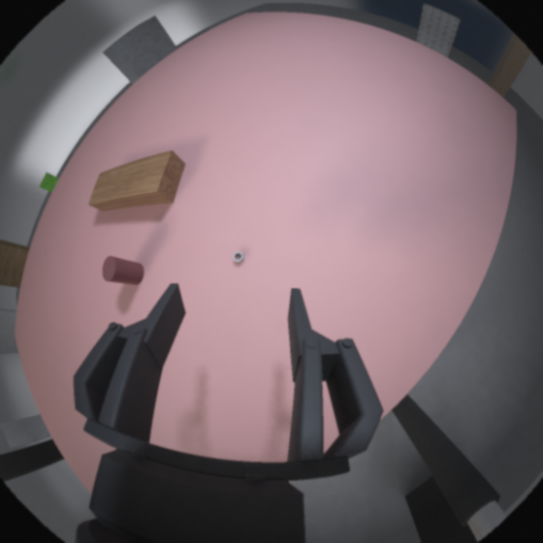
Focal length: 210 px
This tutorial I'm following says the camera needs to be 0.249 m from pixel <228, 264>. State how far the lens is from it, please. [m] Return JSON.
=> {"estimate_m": 0.206}
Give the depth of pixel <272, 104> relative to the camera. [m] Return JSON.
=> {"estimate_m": 0.226}
